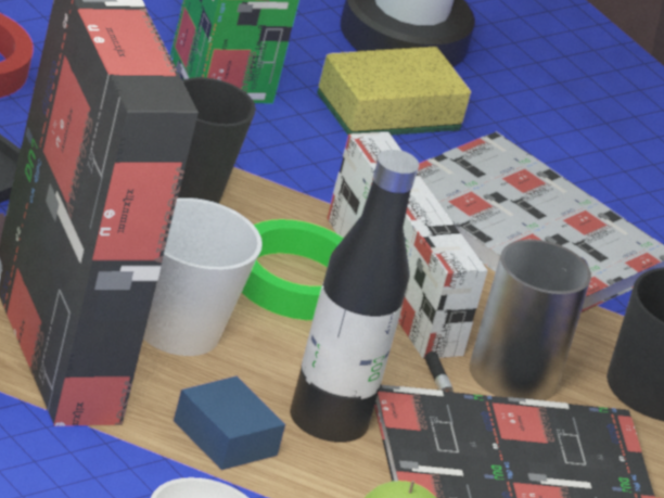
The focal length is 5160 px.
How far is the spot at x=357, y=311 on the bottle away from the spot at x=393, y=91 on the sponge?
Approximately 0.45 meters.
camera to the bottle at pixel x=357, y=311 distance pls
That's 3.73 meters.
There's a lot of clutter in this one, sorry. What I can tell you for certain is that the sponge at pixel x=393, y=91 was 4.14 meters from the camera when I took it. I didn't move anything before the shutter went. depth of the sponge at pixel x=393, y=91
According to the information above, 4.14 meters.
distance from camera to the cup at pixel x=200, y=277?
The depth is 3.79 meters.
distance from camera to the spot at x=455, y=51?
The camera is 4.25 meters from the spot at x=455, y=51.
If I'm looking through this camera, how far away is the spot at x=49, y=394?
3.74 meters from the camera.
